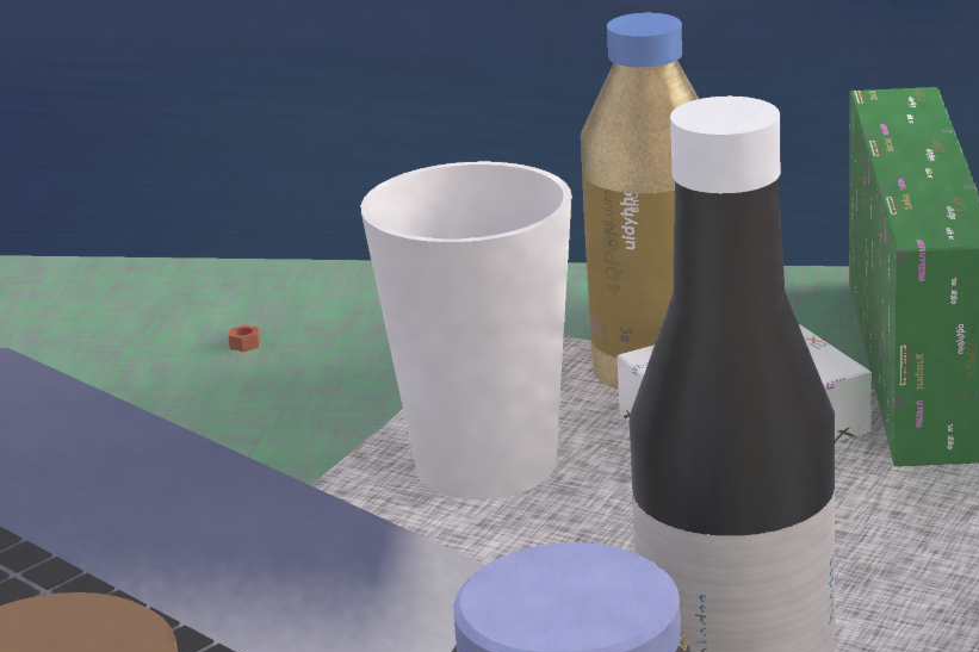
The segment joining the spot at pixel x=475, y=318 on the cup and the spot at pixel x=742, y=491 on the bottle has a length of 25 centimetres.
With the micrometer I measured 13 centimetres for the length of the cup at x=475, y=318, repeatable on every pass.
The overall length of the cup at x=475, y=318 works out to 13 centimetres.
